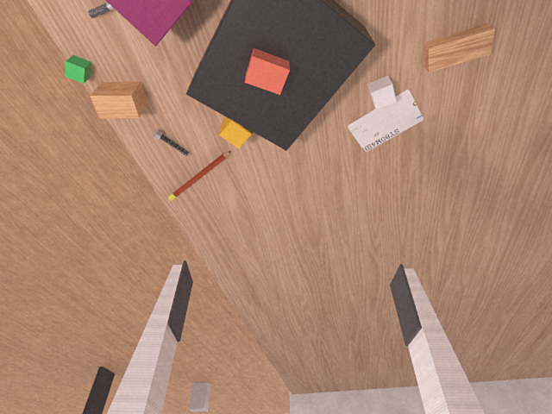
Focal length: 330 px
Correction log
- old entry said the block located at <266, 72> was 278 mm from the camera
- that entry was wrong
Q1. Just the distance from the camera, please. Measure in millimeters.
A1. 309 mm

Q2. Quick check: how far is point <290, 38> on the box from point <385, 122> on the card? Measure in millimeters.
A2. 190 mm

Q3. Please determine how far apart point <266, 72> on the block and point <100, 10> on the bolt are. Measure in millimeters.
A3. 187 mm

